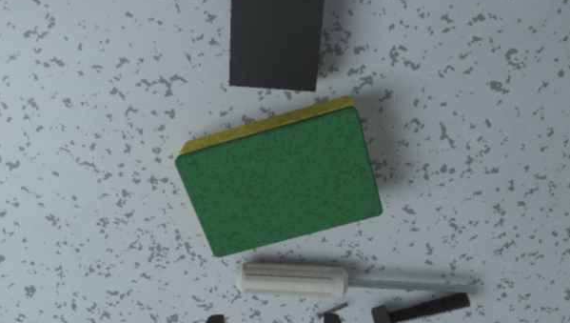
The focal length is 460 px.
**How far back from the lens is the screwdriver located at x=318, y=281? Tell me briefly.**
Close to 0.261 m.

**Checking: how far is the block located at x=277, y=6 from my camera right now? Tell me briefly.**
0.2 m from the camera.

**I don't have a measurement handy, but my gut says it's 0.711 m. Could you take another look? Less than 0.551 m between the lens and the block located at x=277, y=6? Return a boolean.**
True

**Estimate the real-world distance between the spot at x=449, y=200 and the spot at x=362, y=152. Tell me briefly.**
About 0.073 m, straight-line.

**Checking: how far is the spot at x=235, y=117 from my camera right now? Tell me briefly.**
Depth: 0.242 m.

